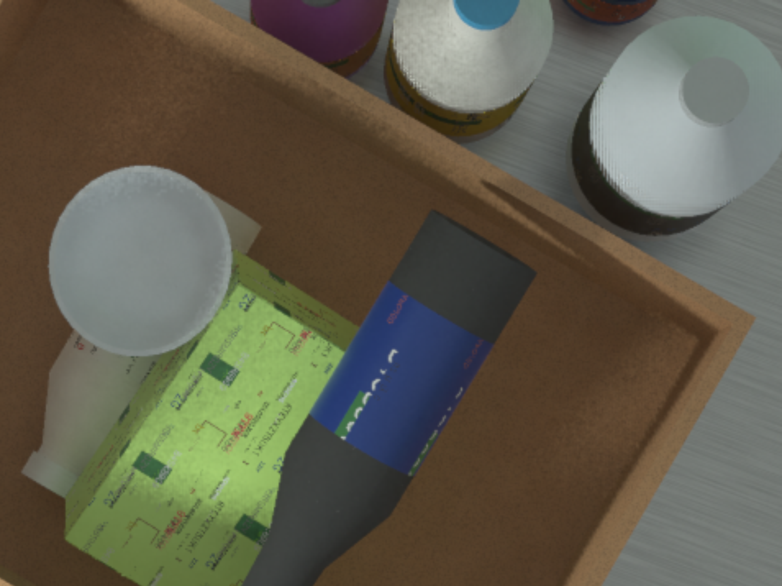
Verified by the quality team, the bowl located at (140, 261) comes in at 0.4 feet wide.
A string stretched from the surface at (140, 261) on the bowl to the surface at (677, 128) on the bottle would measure 1.4 feet.
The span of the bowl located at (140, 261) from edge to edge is 0.4 feet.
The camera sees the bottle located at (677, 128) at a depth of 8 feet.
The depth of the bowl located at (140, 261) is 8.8 feet.
